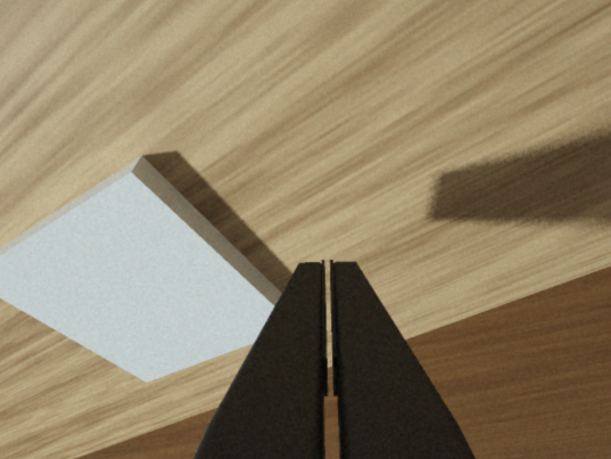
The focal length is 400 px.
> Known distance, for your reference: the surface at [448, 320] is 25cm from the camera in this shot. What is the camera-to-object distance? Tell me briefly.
The range from the camera to the surface at [448, 320] is 25cm.
